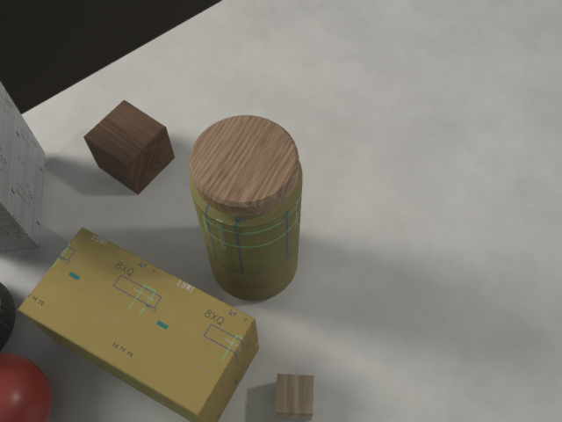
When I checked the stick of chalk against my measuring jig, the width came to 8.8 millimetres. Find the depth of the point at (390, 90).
548 millimetres
